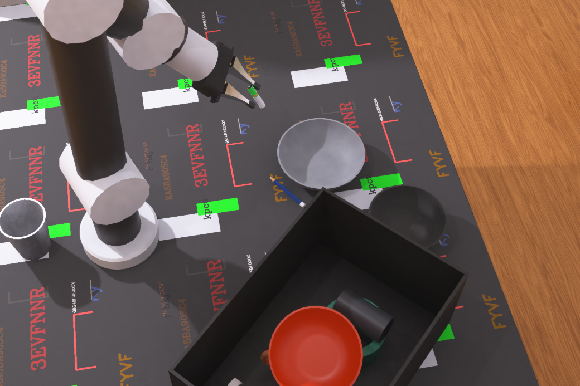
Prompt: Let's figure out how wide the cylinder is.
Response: 0.04m

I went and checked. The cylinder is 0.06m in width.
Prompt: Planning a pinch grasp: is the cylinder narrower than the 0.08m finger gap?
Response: yes

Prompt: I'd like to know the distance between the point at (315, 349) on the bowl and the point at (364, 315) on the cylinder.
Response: 0.13m

